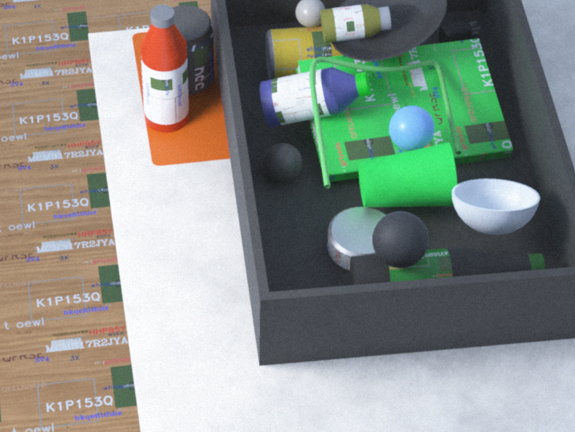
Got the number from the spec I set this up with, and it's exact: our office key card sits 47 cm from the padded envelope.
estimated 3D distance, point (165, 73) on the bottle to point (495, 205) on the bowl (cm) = 45
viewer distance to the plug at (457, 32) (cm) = 248
